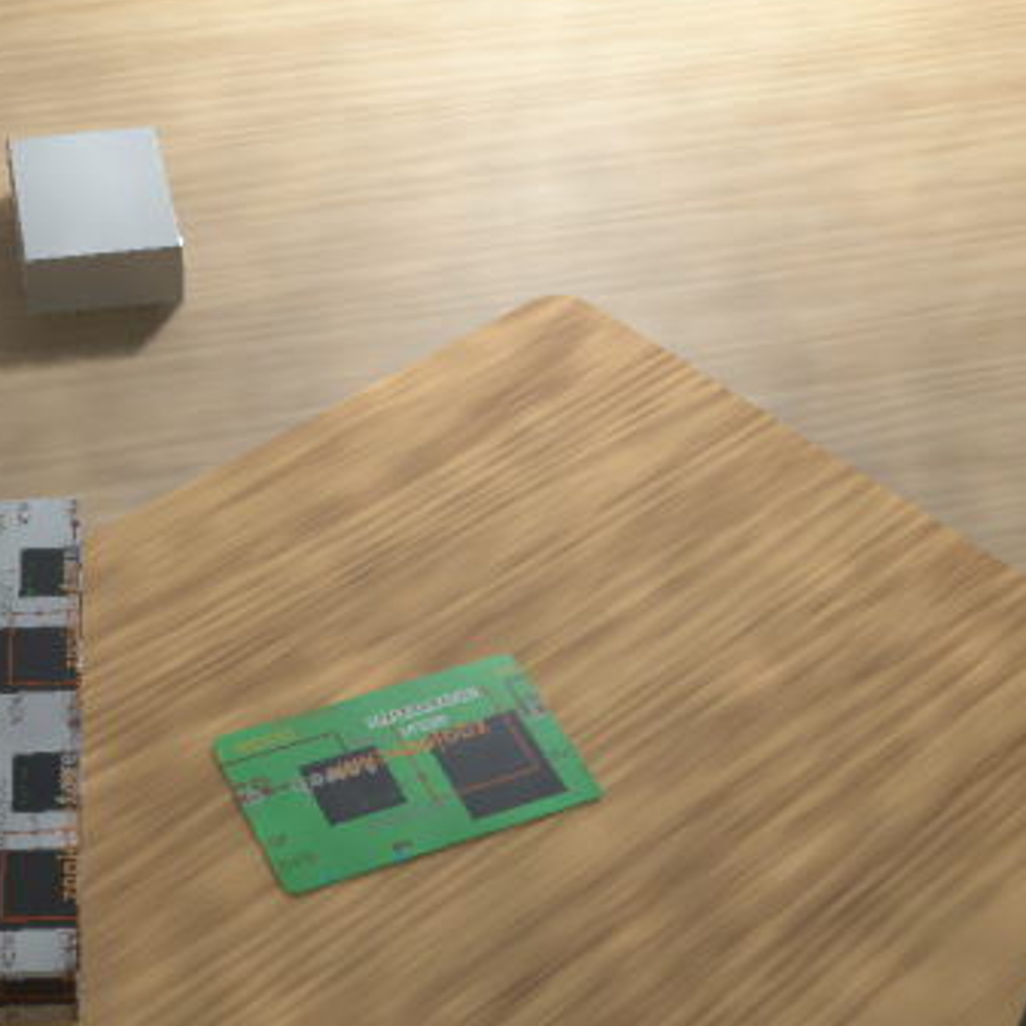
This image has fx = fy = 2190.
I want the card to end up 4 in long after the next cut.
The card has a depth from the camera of 22 in.
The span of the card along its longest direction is 3 in.
